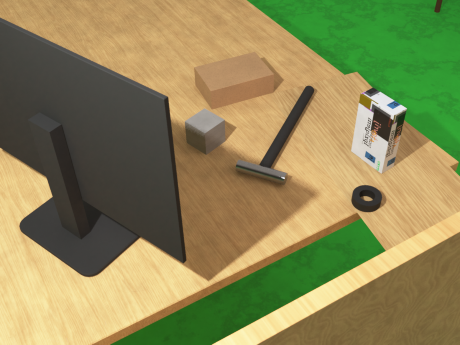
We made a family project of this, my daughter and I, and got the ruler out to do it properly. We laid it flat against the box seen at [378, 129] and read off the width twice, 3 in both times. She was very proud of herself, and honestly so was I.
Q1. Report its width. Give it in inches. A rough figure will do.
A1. 3 in

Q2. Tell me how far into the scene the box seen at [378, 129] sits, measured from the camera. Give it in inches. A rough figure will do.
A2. roughly 37 in

